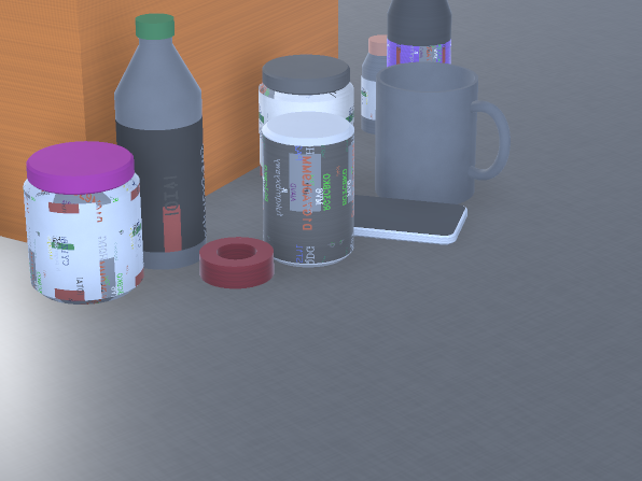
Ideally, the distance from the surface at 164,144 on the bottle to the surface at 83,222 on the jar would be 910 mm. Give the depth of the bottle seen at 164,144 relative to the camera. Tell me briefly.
1237 mm, roughly.
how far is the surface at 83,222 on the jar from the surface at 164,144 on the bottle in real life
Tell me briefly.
About 96 mm.
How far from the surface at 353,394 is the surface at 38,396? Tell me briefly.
Around 214 mm.
